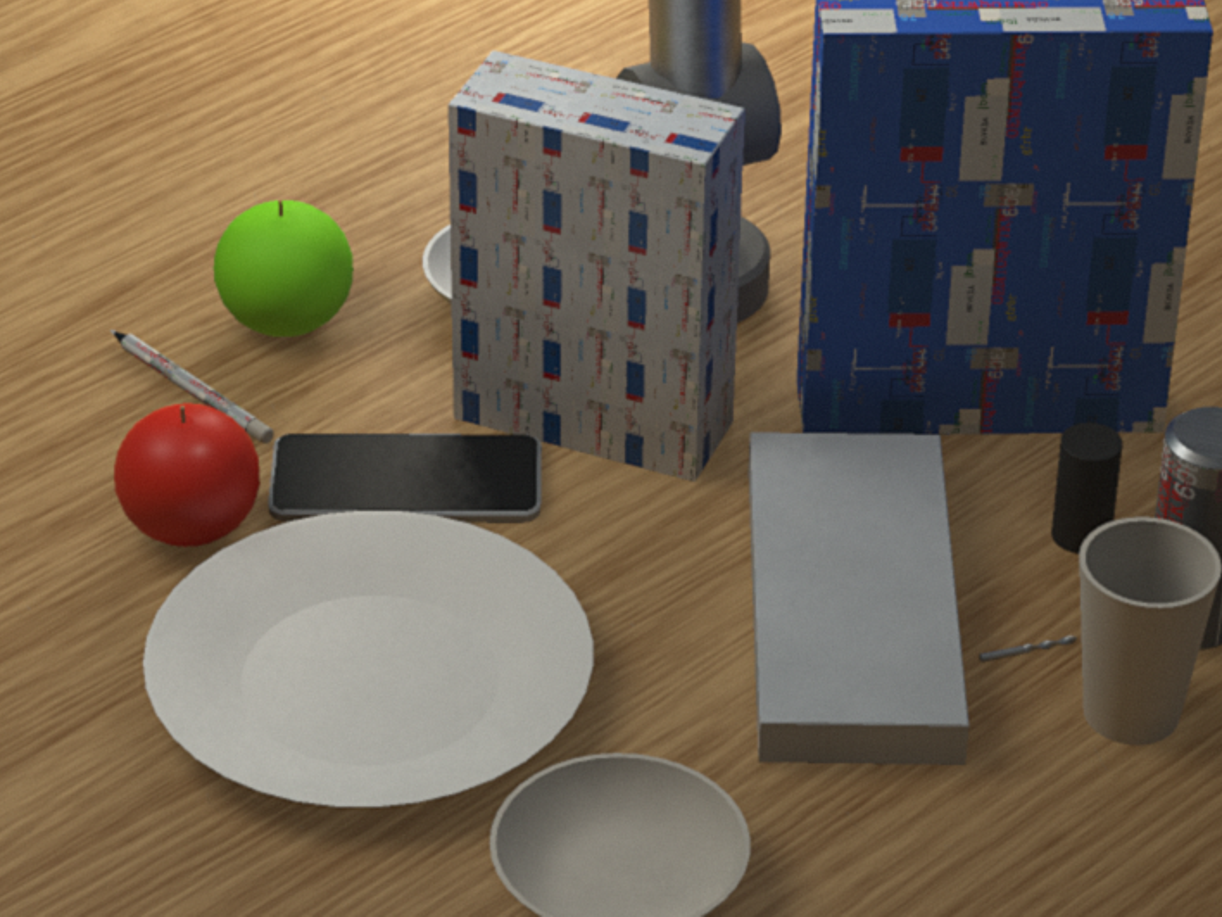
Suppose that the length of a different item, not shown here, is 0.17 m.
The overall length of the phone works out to 0.15 m.
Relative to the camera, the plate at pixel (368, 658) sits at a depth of 2.09 m.
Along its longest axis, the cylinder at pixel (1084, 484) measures 0.08 m.
